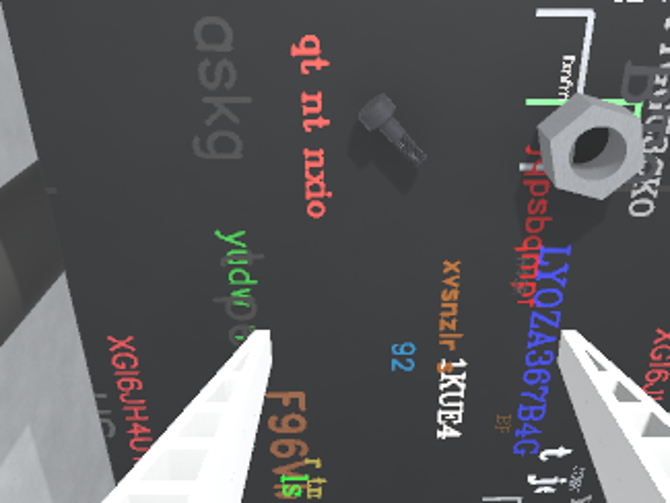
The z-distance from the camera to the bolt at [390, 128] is 25.5 centimetres.
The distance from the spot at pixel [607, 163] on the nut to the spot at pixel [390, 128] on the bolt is 9.8 centimetres.
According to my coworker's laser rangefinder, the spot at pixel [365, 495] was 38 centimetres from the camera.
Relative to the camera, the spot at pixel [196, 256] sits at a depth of 30.2 centimetres.
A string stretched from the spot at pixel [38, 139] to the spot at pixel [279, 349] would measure 15.2 centimetres.
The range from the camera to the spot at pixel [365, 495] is 38 centimetres.
